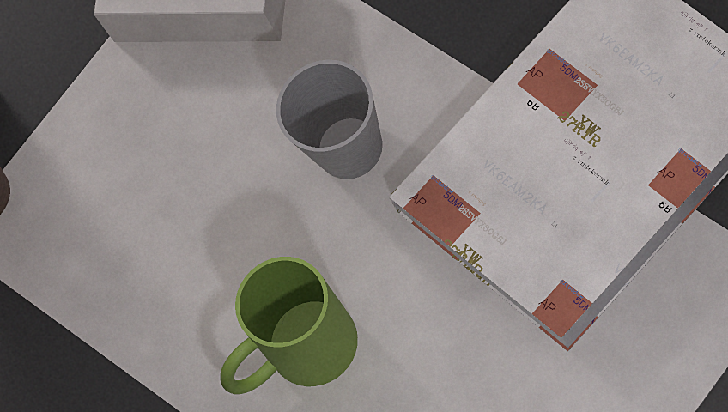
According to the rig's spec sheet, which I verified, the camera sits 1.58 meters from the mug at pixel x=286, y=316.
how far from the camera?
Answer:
1.58 meters
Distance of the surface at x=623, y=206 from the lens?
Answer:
1.53 meters
